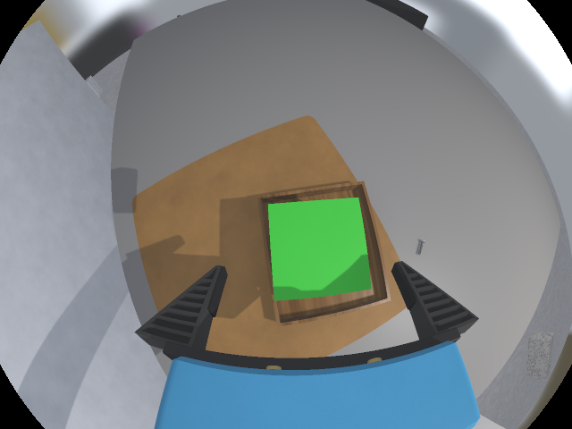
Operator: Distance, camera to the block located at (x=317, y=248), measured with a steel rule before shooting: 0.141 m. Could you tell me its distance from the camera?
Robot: 0.141 m.
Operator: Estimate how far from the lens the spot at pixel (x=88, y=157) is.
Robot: About 0.488 m.
